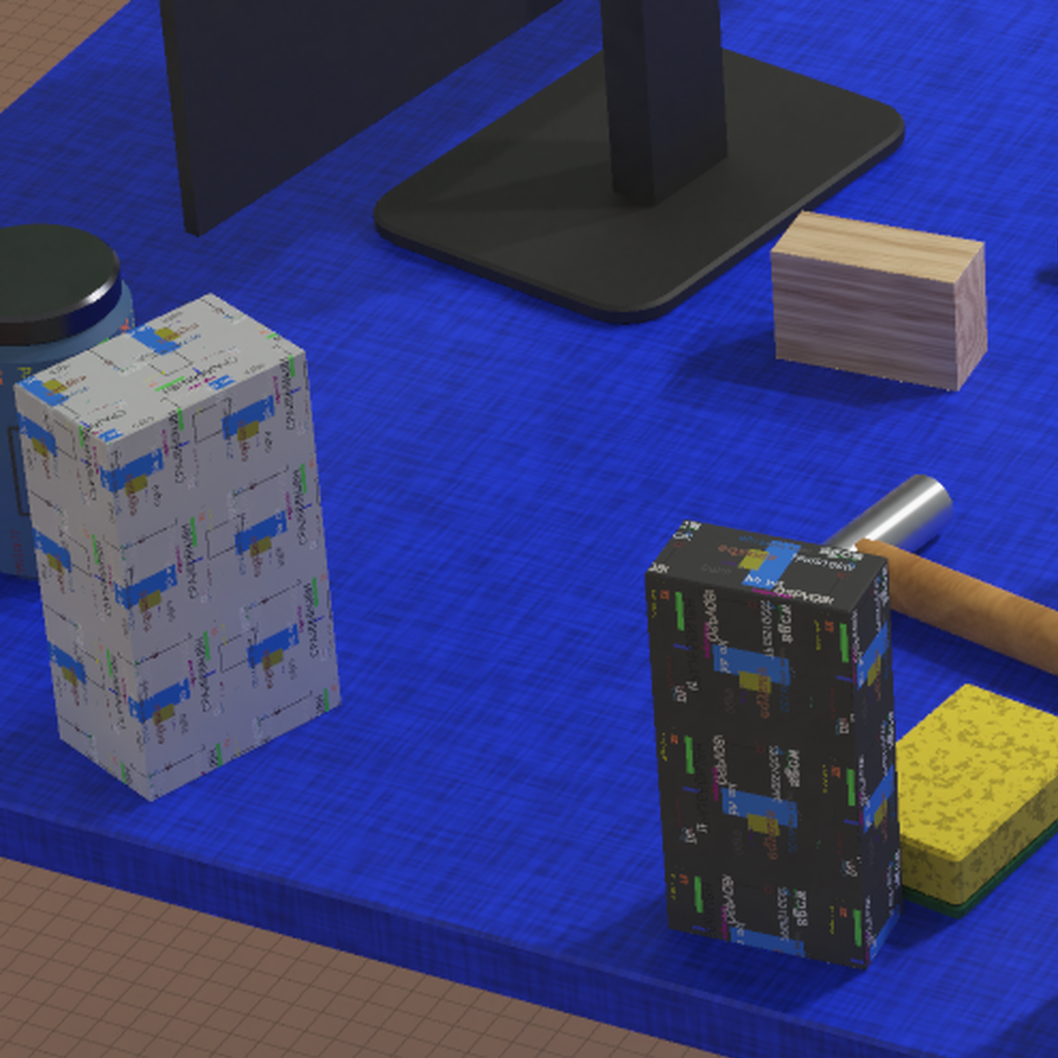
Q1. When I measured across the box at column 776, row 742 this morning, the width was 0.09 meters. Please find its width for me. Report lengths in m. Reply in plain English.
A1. 0.09 metres

